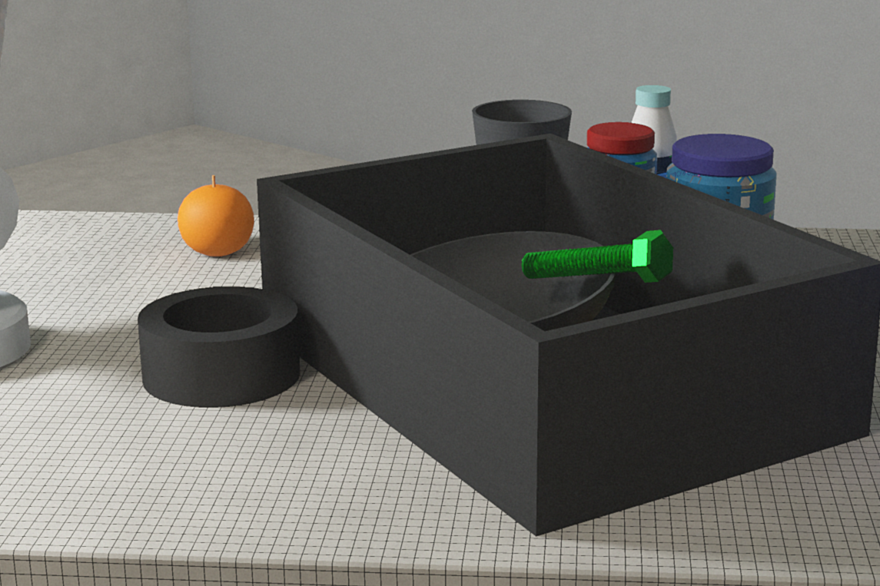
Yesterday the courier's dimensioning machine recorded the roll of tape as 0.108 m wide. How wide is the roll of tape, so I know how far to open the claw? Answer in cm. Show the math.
Actual span = 10.8 cm (as stated)
No estimate is needed, so the answer is 10.8 cm.
